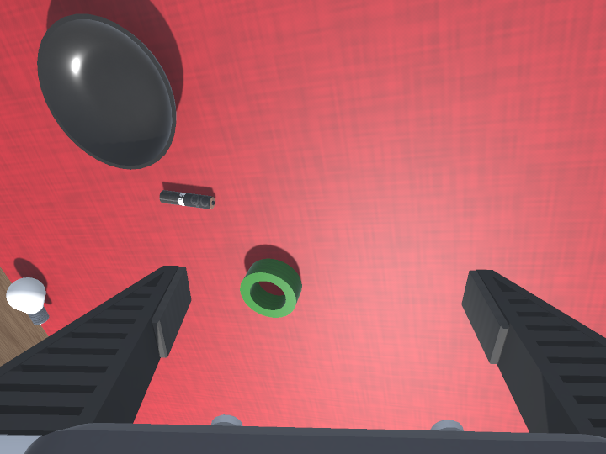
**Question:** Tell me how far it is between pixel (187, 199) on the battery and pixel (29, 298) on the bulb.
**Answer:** About 24 cm apart.

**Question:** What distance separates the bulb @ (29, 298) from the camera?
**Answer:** About 42.8 cm from the camera.

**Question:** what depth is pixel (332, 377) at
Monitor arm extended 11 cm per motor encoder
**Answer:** Close to 41.1 cm.

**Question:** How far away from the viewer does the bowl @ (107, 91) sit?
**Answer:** Around 29.7 cm.

